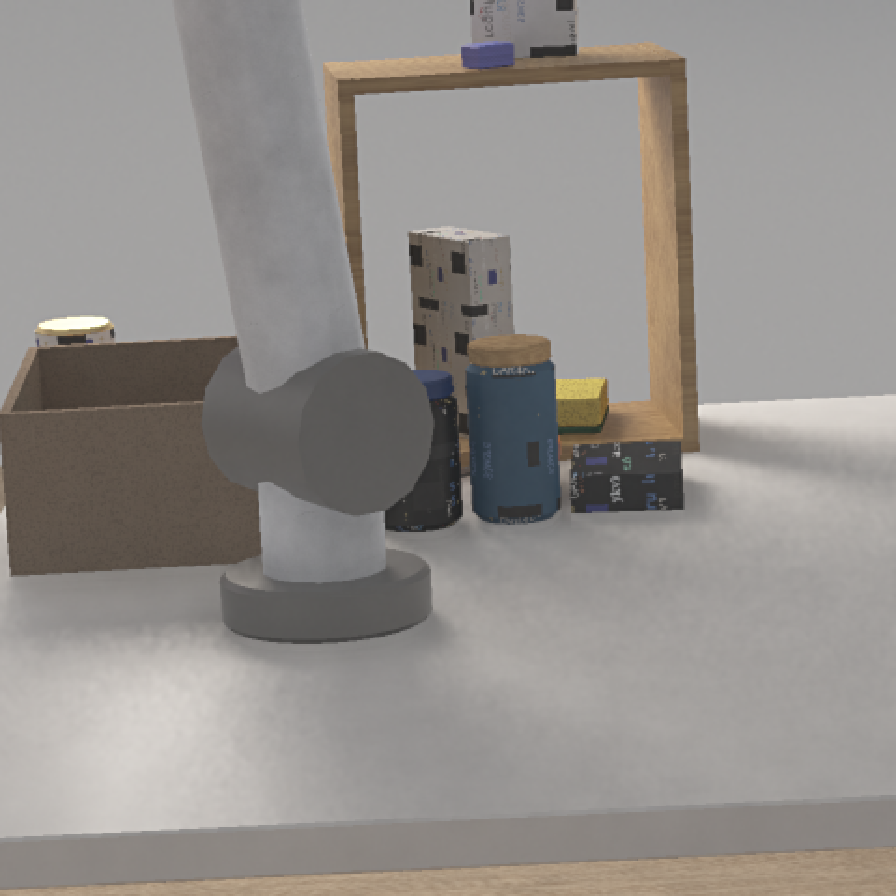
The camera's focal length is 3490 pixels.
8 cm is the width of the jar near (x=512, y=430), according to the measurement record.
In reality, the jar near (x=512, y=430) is 8 cm wide.
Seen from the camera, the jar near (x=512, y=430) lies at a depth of 317 cm.
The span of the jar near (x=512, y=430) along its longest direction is 17 cm.
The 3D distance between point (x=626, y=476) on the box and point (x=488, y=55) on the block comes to 47 cm.
